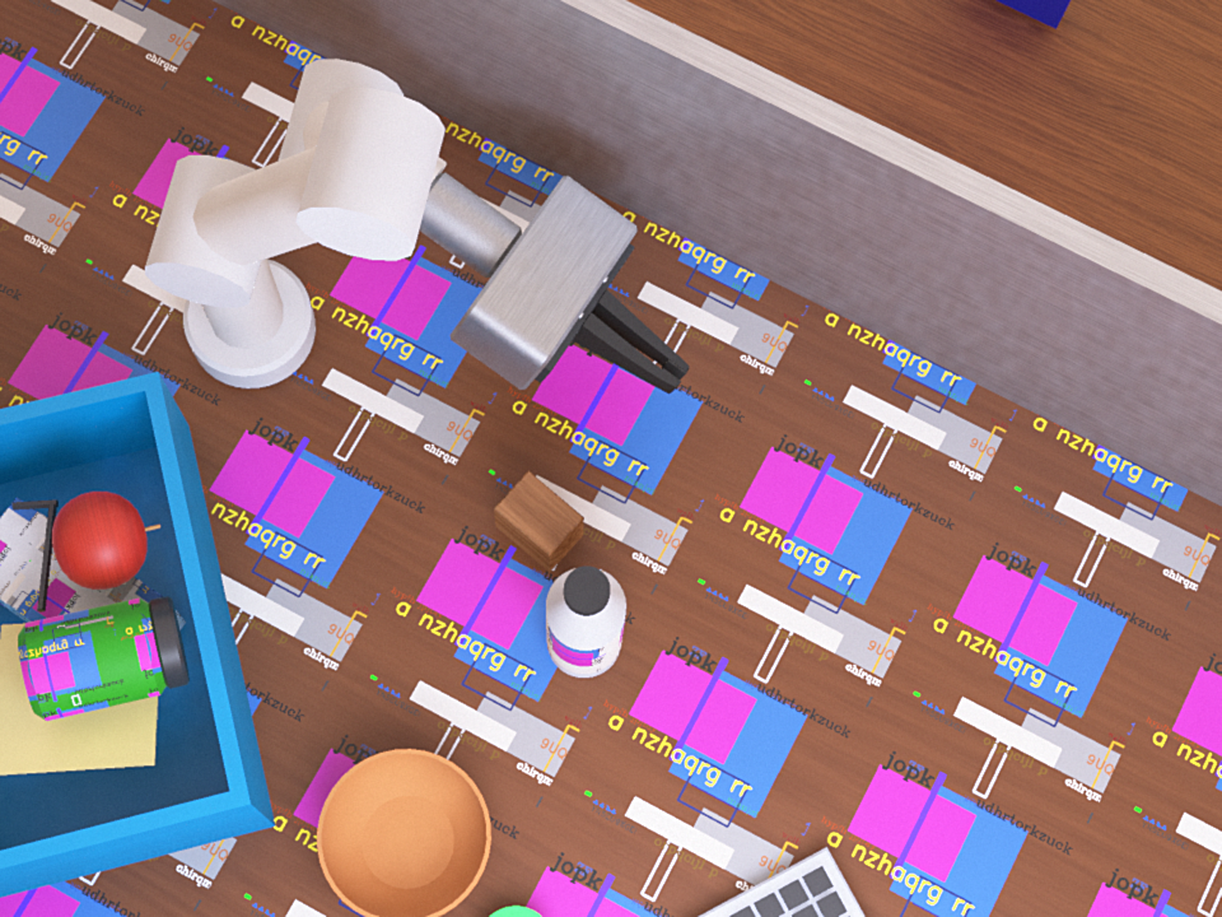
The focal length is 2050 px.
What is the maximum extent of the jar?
about 0.1 m
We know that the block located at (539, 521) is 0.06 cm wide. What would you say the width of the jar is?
about 0.06 m
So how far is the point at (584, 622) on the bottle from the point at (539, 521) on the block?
about 0.13 m
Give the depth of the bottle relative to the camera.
about 1.33 m
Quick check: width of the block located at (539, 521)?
It looks closer to 0.06 m, so I'd double-check that 0.06 cm.
